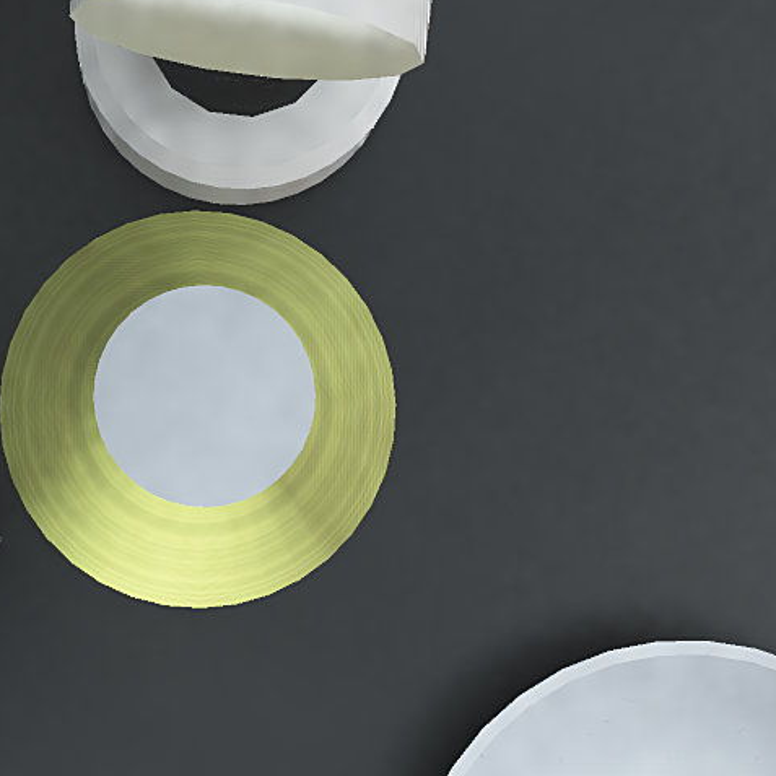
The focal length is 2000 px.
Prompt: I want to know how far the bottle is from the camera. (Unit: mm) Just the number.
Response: 270

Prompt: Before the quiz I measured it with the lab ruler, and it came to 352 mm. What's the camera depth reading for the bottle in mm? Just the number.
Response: 352

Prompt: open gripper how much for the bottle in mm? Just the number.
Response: 83

